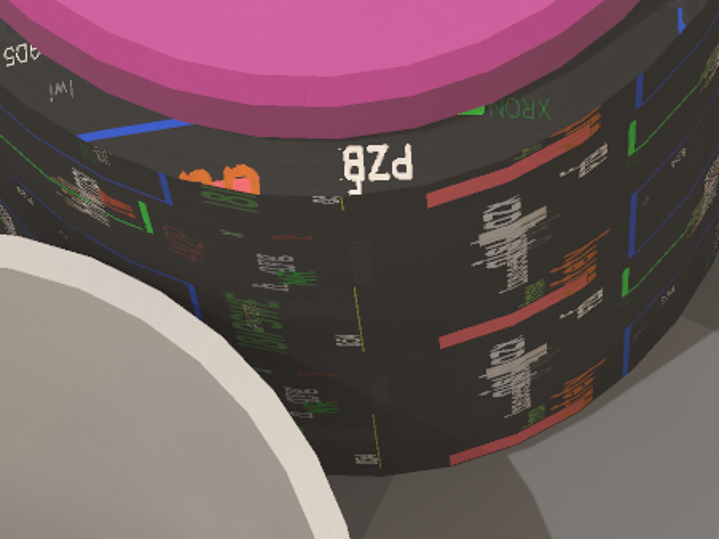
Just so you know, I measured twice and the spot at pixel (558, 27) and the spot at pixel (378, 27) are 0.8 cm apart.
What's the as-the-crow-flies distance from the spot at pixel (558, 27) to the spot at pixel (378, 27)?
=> 0.8 cm
